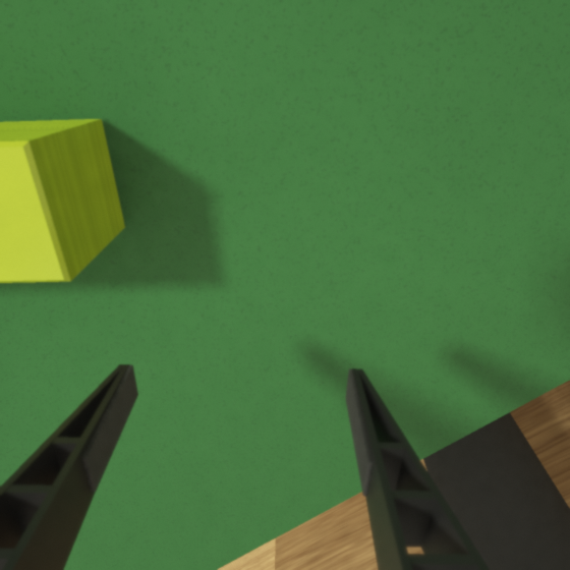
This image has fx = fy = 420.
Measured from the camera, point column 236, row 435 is 217mm away.
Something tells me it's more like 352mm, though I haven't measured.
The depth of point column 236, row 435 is 217mm.
